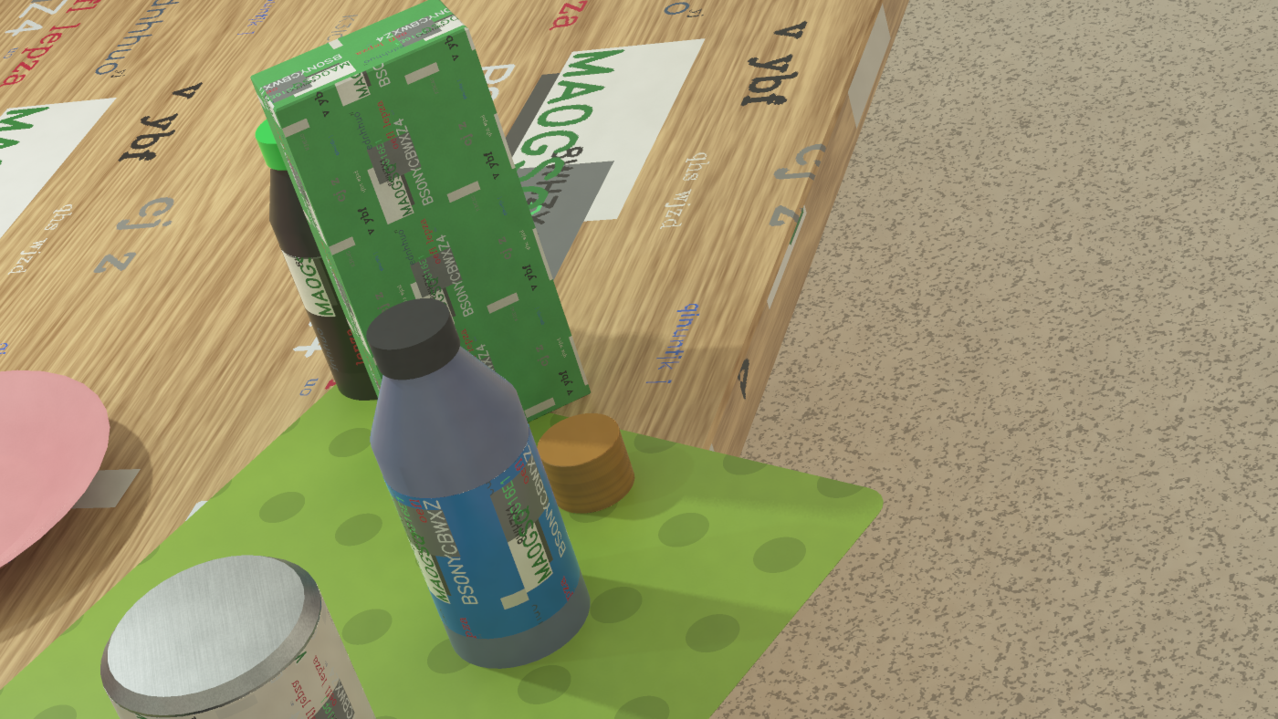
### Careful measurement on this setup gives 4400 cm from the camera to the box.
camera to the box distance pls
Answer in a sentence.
I think there's been a mix-up: it looks like 93.9 cm, not 4400 cm.

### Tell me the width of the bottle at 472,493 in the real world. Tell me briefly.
Probably around 5.4 cm.

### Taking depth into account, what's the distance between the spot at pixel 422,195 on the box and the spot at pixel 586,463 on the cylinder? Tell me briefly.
12.3 cm or so.

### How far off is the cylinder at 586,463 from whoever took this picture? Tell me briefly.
Roughly 93.1 cm.

